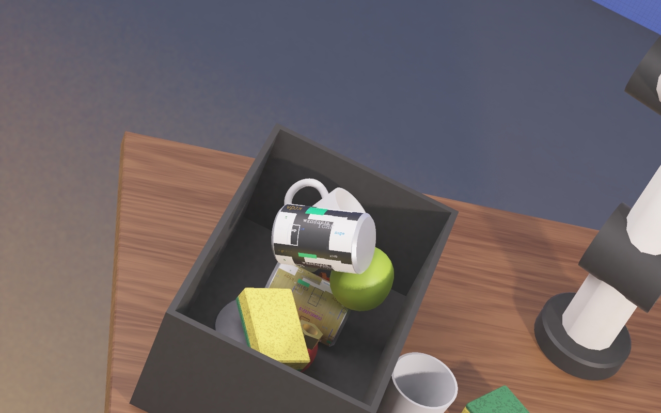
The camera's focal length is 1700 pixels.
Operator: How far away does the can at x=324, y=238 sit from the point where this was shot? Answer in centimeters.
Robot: 202
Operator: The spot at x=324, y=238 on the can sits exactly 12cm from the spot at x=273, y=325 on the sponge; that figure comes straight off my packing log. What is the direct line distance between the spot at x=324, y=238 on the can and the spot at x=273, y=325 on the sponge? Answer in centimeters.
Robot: 12
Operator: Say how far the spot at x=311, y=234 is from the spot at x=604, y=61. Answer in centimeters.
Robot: 242
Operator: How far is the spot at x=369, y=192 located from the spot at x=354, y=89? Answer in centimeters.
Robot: 172
